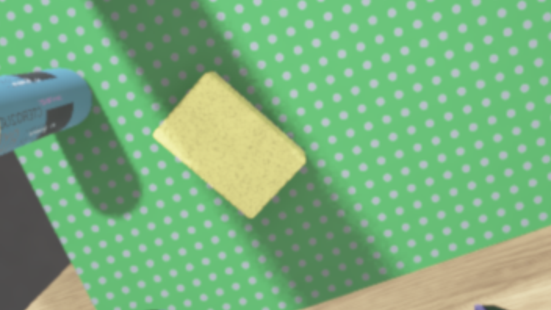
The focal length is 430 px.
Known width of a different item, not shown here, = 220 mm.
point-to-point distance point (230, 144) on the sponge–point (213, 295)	166 mm
